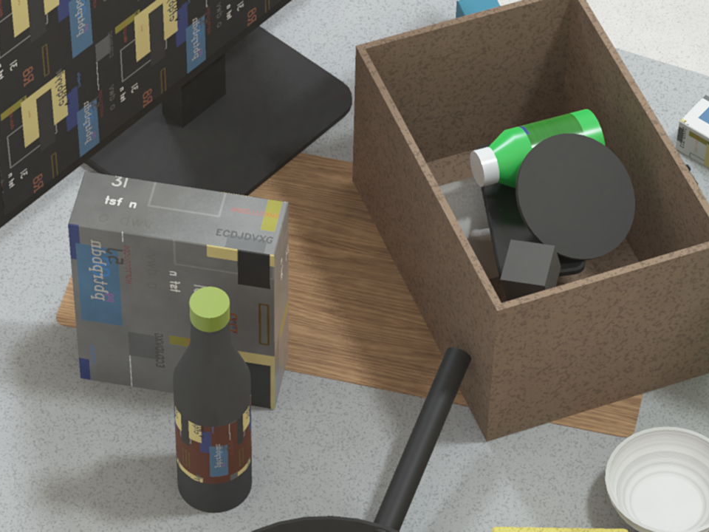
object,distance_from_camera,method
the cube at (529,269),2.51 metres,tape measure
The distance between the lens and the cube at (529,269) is 2.51 metres.
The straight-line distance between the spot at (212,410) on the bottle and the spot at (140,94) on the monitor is 0.36 metres.
